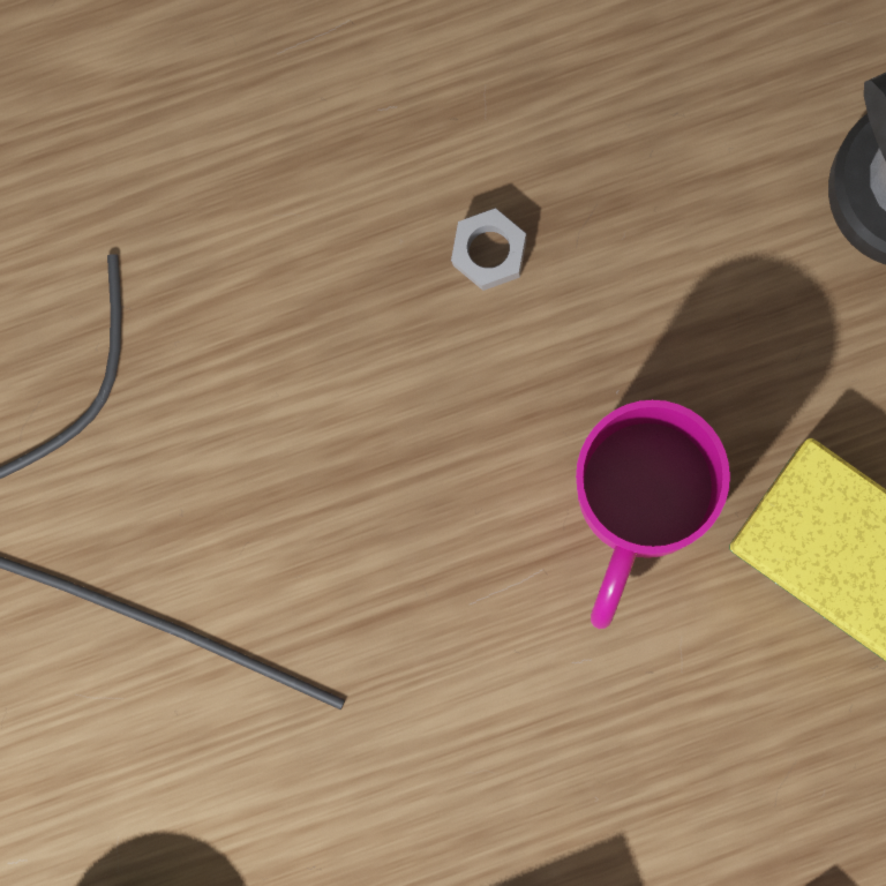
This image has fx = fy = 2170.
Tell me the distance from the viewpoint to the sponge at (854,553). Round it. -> 0.98 m
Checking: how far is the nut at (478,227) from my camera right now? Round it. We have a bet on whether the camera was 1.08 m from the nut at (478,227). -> 1.01 m
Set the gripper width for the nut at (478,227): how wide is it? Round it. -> 0.03 m
